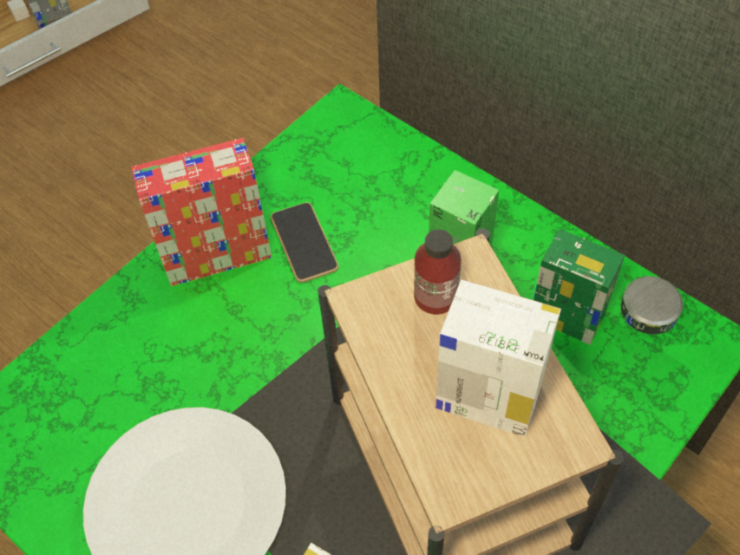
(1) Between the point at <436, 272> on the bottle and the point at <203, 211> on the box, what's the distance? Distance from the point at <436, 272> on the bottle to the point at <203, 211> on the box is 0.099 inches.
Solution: That 0.099 inches doesn't fit this picture. I'd estimate 18 inches.
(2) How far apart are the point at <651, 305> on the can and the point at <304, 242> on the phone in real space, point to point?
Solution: 20.9 inches.
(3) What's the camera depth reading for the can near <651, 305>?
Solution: 54.7 inches.
